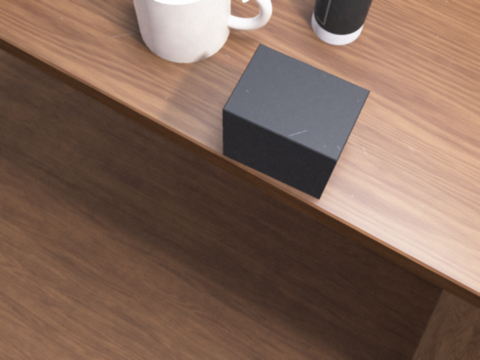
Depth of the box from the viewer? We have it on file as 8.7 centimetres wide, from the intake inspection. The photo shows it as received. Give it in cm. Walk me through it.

Actual size ≈ 8.7 cm (as stated)
Edge pixels: (232, 92), (344, 145)
Apparent size = √((344 - 232)² + (145 - 92)²) = 124 px
Focal length ≈ 580 px
Distance = focal length · actual size / apparent size = 580 · 8.7 / 124 = 40.7 cm
